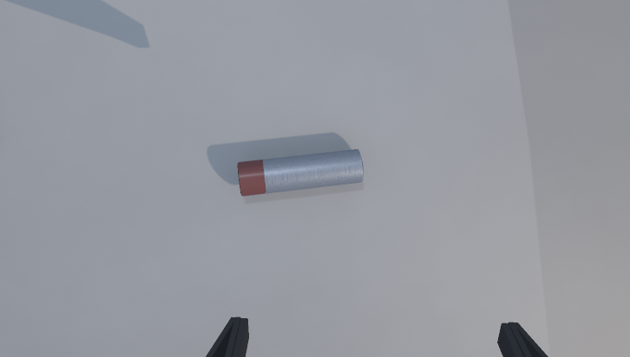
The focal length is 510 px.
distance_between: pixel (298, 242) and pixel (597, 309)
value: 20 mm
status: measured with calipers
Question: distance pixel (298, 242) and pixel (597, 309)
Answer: It looks closer to 20 cm, so I'd double-check that 20 mm.

